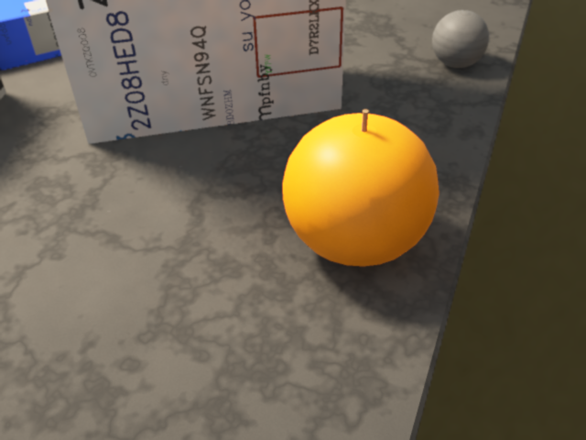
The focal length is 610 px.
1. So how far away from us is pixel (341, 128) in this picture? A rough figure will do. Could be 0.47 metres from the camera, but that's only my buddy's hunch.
0.27 metres
